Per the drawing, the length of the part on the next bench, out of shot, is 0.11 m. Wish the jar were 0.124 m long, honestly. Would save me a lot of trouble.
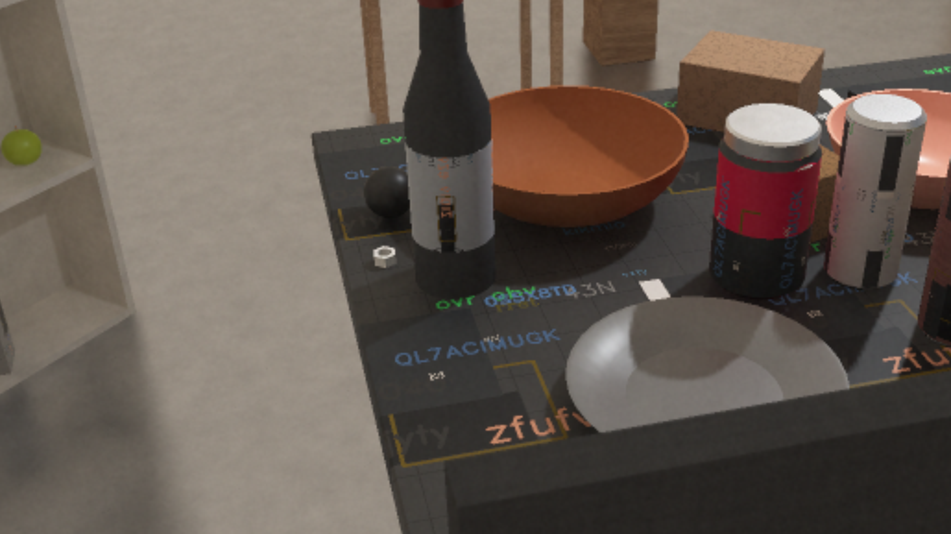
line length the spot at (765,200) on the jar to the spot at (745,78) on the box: 0.269 m
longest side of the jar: 0.137 m
